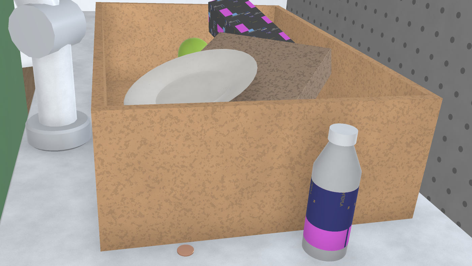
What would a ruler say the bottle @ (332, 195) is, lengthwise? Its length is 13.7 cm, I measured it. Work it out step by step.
Physical span ≈ 13.7 cm (from the question)
There's nothing to calculate: the length is 13.7 cm.
